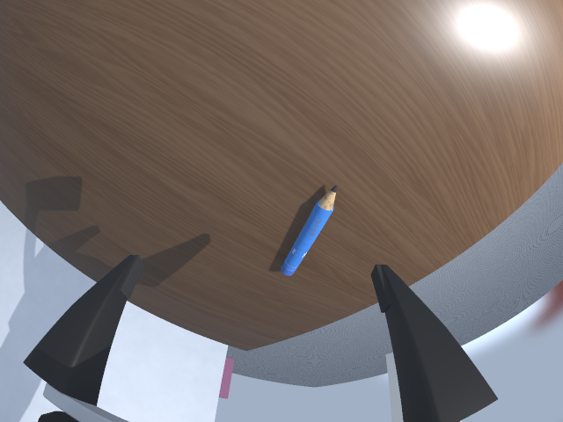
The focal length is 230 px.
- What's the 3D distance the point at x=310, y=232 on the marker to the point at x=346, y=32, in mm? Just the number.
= 140
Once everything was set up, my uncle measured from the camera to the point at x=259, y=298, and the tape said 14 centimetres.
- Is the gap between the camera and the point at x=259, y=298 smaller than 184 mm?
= yes
